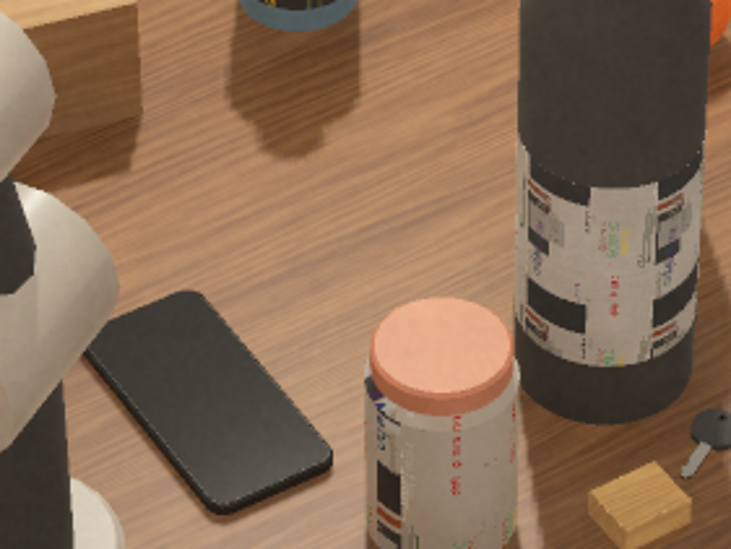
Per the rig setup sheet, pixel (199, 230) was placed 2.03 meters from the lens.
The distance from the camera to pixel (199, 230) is 2.03 meters.
